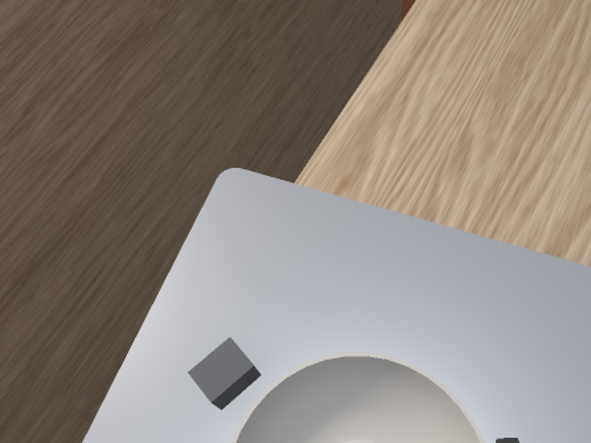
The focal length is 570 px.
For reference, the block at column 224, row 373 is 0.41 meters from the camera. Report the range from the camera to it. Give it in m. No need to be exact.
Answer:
That's 0.41 meters.
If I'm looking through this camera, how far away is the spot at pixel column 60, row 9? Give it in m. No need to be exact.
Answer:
The camera is 0.65 meters from the spot at pixel column 60, row 9.
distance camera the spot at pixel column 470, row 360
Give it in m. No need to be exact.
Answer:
Depth: 0.42 meters.
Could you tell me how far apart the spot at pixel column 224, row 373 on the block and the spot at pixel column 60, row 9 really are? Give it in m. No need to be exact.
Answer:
0.47 meters
